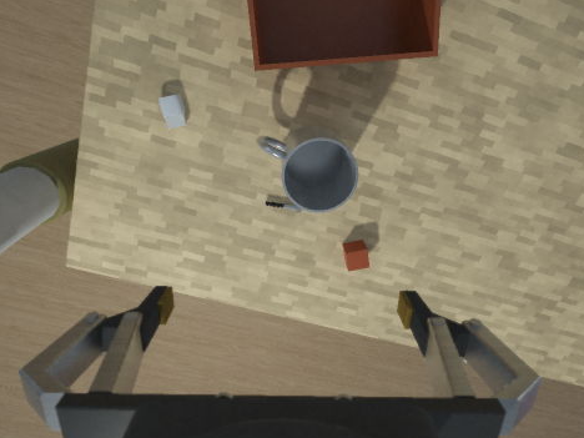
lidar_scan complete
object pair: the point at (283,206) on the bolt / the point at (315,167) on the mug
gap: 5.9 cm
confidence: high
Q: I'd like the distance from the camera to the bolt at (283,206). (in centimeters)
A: 45.3 cm
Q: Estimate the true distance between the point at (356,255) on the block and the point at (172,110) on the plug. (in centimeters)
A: 26.5 cm
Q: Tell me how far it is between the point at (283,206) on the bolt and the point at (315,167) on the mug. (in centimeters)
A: 5.9 cm
